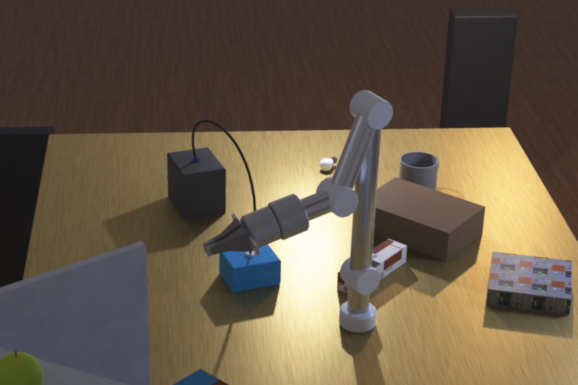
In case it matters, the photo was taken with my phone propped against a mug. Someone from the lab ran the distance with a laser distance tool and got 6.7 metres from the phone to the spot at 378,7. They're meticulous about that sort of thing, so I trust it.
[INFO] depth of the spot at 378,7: 6.7 metres
